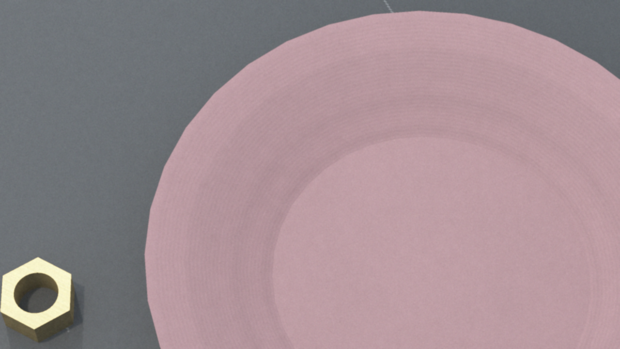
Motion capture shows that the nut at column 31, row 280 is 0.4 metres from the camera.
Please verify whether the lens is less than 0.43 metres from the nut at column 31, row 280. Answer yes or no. Yes
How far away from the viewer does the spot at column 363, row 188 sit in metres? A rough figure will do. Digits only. 0.42
